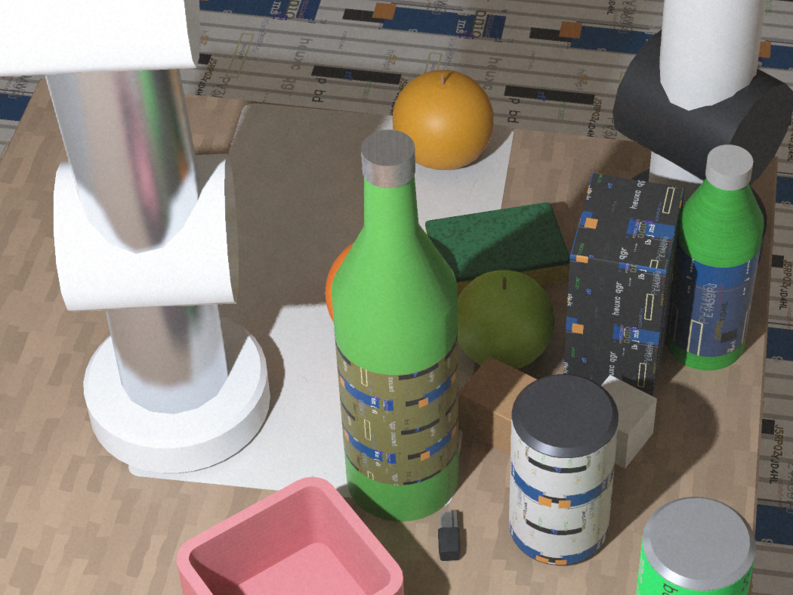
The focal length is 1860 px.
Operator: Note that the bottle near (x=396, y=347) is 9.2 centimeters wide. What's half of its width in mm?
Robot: 46
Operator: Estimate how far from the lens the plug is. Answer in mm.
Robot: 1502
